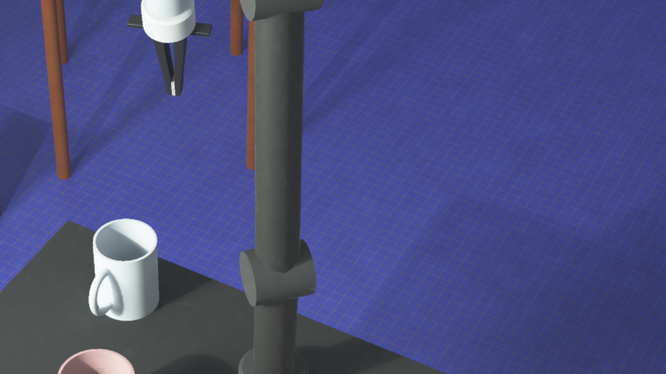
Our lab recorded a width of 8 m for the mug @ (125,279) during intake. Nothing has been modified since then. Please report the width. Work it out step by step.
8 m can't be right, so I'll go by the picture.
Depth: about 189.0 cm
Opposite edges: (95, 269), (157, 269)
Apparent size = 157 - 95 = 62 px
Focal length: about 1570 px
Real size = depth * apparent size / focal length = 189.0 * 62 / 1570 = 7.5 cm
